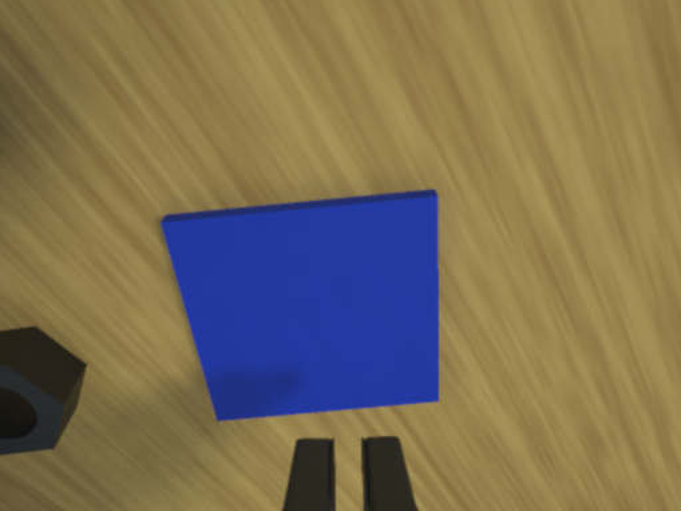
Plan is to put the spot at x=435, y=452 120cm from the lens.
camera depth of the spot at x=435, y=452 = 22cm
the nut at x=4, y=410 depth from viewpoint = 19cm
